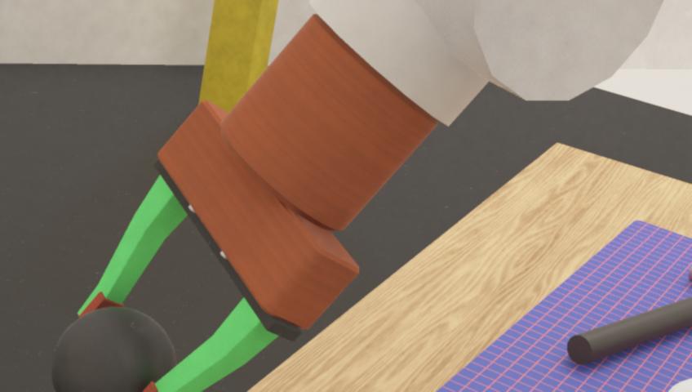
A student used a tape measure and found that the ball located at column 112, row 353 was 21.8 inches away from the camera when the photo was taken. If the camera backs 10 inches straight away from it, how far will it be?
Going by the figure you gave, it's 31.8 inches.
